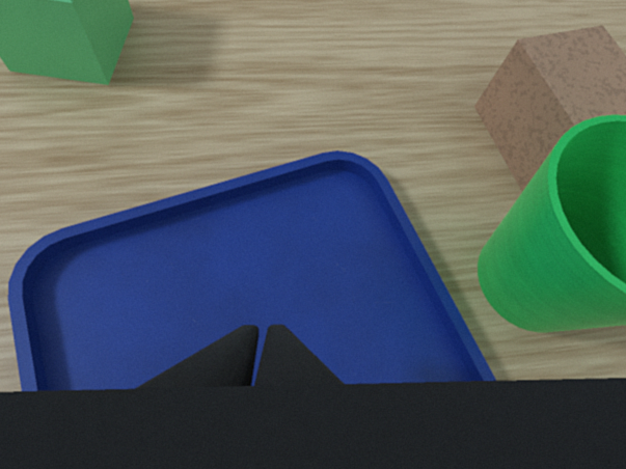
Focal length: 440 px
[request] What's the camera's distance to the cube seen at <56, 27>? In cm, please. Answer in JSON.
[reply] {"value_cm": 21.2}
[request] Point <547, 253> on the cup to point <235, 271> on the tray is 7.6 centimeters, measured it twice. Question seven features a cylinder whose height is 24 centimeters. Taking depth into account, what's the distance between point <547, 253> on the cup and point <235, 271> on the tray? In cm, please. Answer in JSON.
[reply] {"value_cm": 7.6}
